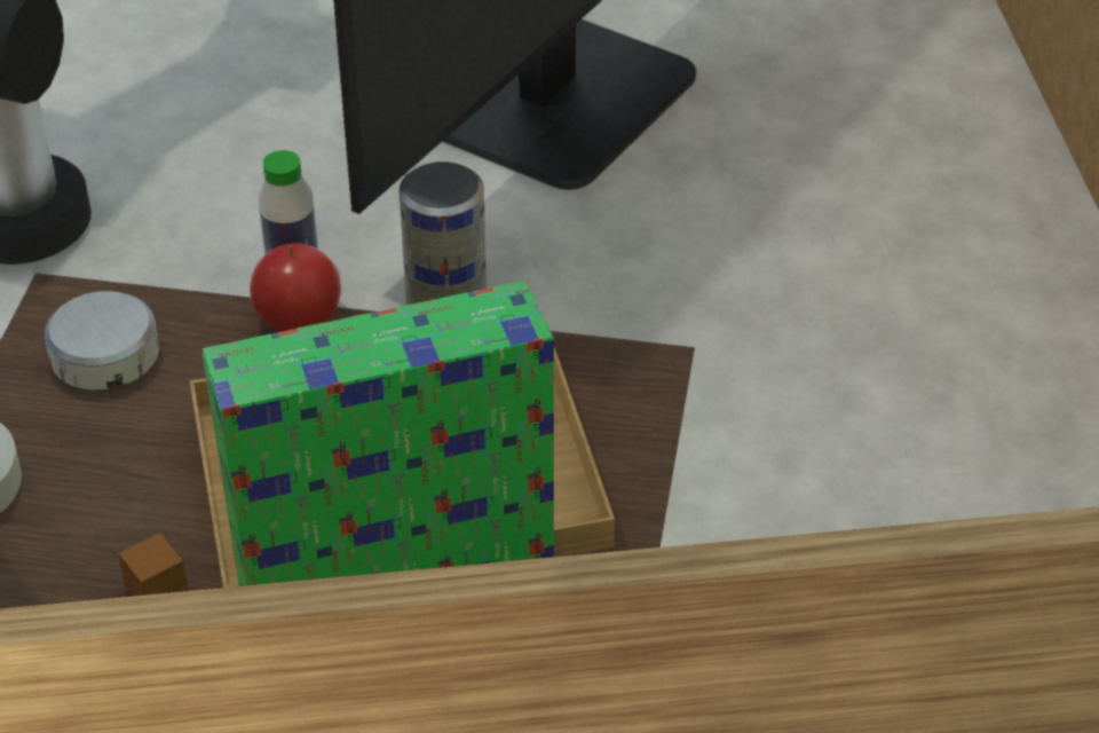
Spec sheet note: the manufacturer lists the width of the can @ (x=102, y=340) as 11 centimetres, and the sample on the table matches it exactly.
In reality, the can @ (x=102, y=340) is 11 centimetres wide.
